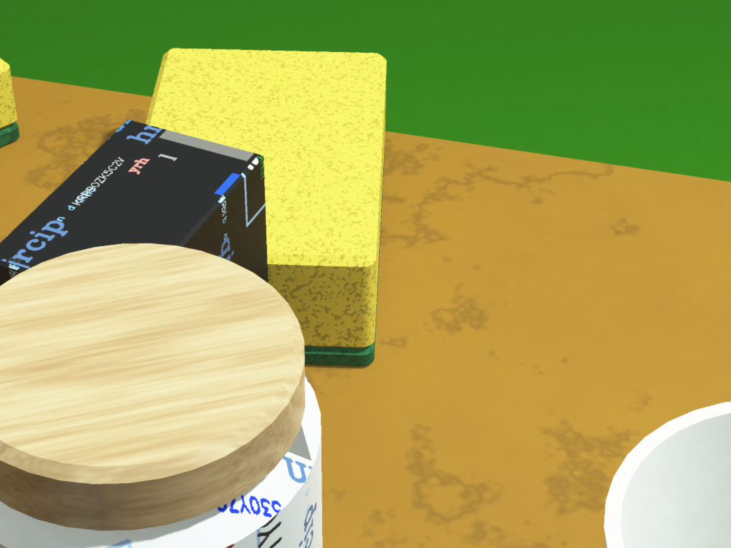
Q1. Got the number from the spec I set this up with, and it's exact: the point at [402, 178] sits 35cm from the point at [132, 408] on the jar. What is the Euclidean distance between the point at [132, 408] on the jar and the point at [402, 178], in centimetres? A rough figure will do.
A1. 35cm

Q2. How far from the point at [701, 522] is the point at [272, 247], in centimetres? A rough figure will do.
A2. Approximately 19cm

